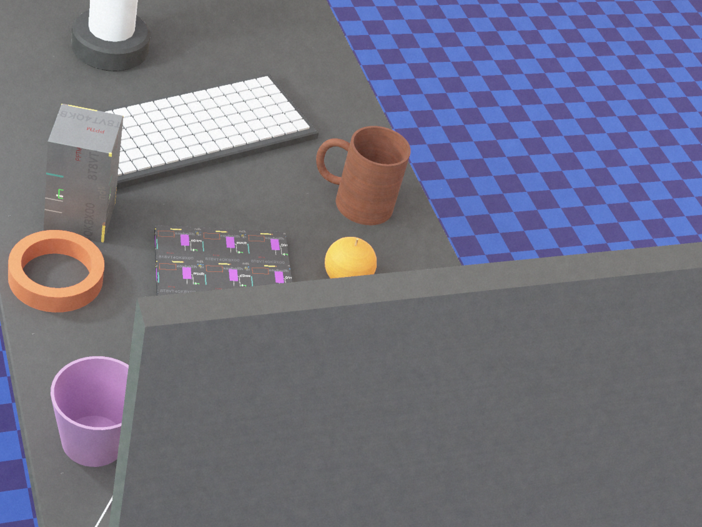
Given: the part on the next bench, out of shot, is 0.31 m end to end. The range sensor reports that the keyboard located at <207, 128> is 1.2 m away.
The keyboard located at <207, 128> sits 1.2 m from the camera.
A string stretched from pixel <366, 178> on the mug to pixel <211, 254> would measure 0.15 m.
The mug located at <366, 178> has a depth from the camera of 1.13 m.
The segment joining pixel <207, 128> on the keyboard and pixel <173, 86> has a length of 0.08 m.
